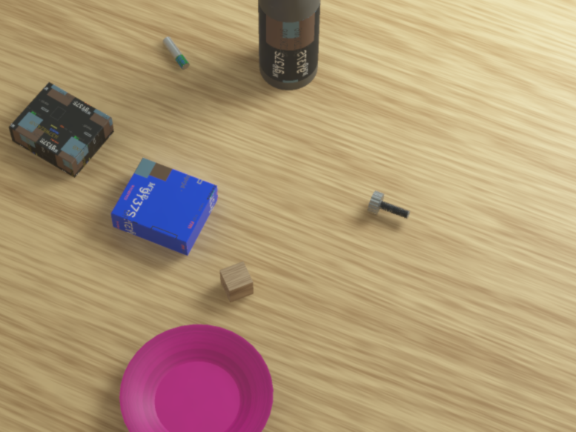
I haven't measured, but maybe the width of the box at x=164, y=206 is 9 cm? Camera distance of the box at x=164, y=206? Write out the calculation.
Physical span ≈ 9.3 cm
Edge pixels: (124, 190), (205, 221)
Apparent span = √((205 − 124)² + (221 − 190)²) = 87 px
Focal length ≈ 1540 px
Depth = focal length × physical span ÷ apparent span = 1540 × 9.3 ÷ 87 = 164.6 cm
